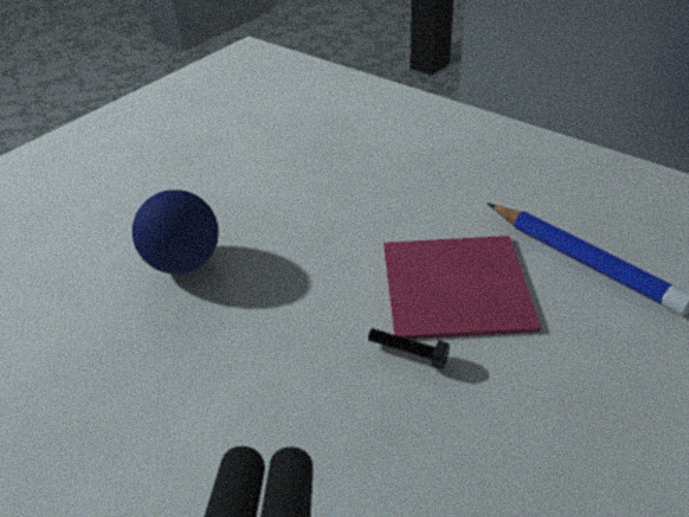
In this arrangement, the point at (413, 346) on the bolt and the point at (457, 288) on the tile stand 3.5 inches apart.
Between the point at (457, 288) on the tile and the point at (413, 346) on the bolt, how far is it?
The straight-line distance between the point at (413, 346) on the bolt and the point at (457, 288) on the tile is 3.5 inches.

